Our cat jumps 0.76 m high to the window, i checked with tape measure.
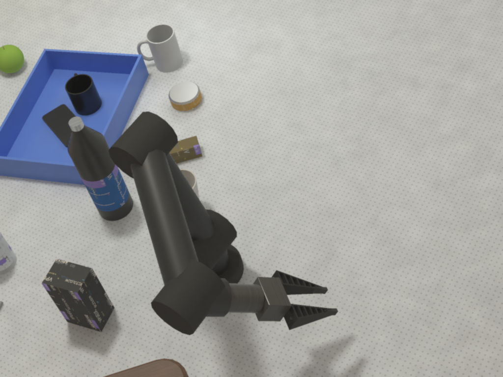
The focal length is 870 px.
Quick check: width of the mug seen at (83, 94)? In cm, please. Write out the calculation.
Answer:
Depth ≈ 231.1 cm
Endpoints: (70, 99), (96, 88)
Size in the image = √((96 − 70)² + (99 − 88)²) = 28 px
Physical size = depth × size in the image ÷ focal length = 231.1 × 28 ÷ 870 = 7.4 cm
